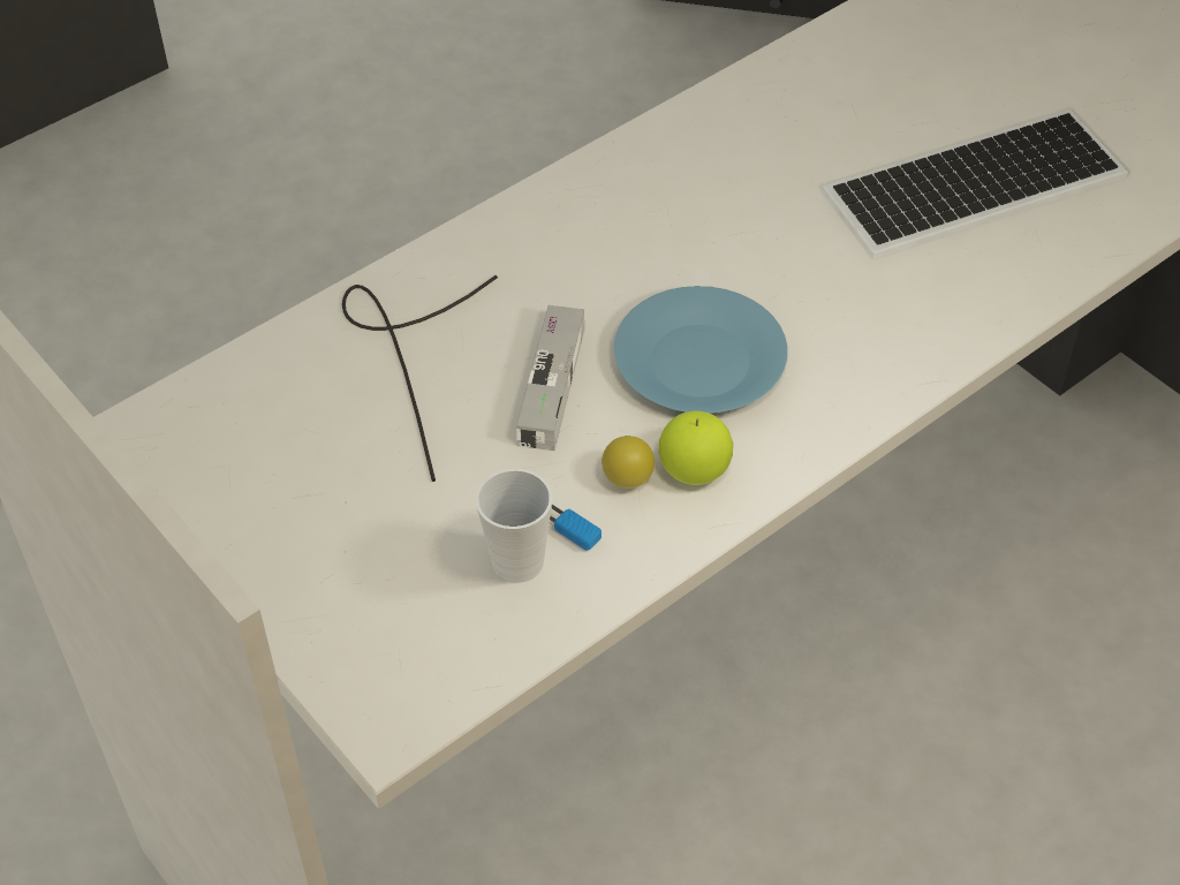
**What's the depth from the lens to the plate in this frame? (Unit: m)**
Looks like 2.12 meters.

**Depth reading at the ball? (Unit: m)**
The camera is 1.96 meters from the ball.

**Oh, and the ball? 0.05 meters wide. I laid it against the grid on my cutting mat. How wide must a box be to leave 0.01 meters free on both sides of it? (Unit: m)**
That would be 0.07 meters.

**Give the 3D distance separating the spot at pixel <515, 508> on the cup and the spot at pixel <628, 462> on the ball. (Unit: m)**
I get 0.12 meters.

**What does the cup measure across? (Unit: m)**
0.06 meters wide.

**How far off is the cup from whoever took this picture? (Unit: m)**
The depth is 1.75 meters.

